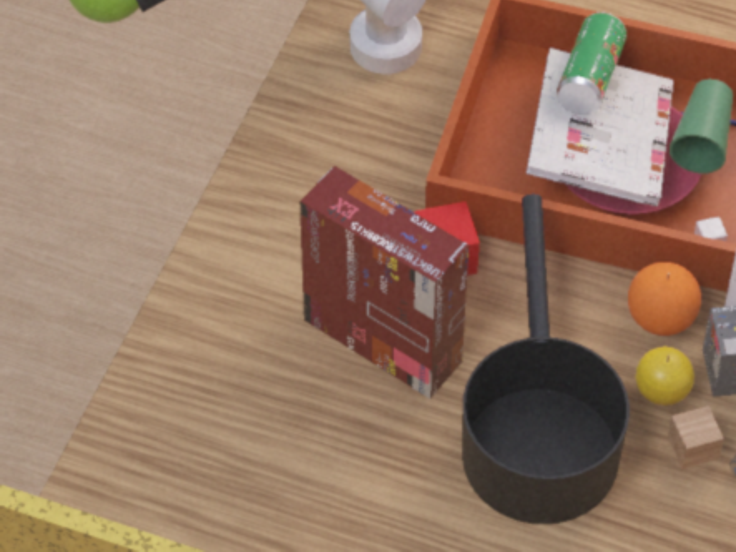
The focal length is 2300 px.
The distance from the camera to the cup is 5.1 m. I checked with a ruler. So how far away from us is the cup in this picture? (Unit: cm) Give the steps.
Distance from the camera ≈ 510.0 cm (as stated)
Answer: 510.0 cm
